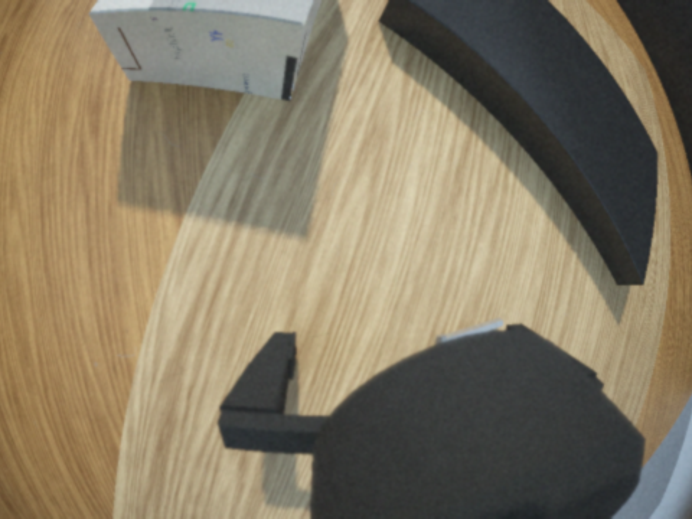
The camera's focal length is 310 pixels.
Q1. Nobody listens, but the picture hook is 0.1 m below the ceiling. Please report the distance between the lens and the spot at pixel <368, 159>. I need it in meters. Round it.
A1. 0.14 m.

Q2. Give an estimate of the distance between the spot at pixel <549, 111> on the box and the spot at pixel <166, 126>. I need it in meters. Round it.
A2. 0.2 m.

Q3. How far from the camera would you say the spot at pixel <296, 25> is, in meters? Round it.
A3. 0.08 m.

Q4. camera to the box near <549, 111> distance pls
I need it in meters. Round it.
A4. 0.14 m.

